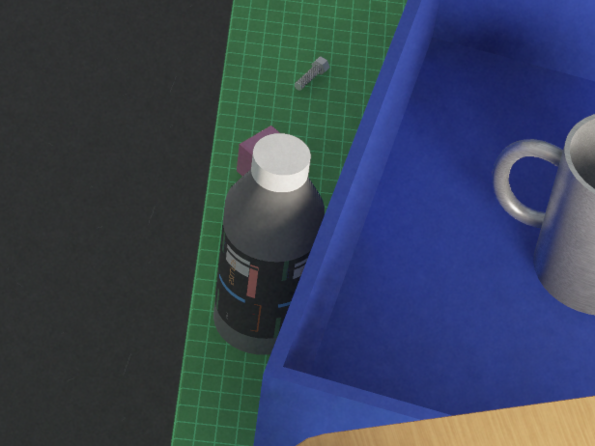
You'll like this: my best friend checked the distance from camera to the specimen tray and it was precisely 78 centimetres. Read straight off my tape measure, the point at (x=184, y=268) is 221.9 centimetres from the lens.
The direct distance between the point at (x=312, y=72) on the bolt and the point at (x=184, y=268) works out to 99.6 centimetres.
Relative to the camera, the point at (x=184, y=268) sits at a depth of 221.9 centimetres.
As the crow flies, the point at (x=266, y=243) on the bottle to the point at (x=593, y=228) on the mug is 19.2 centimetres.
